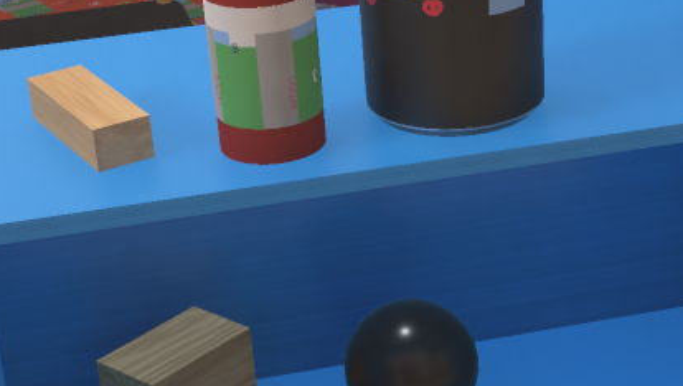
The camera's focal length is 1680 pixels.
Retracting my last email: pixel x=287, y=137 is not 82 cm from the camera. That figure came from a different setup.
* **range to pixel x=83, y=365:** 86.9 cm
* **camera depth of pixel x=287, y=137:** 65.4 cm
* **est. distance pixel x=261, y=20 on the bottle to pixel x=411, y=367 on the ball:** 22.8 cm
